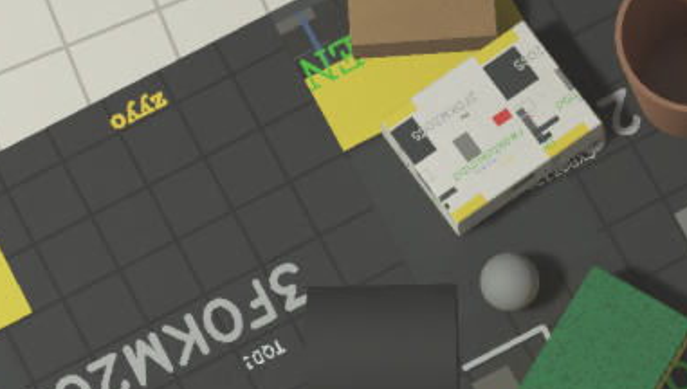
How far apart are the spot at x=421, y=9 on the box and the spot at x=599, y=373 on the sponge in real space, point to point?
0.21 m

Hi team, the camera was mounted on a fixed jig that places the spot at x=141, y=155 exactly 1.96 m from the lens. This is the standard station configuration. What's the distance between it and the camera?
1.96 m

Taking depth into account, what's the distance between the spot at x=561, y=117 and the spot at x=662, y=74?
0.06 m

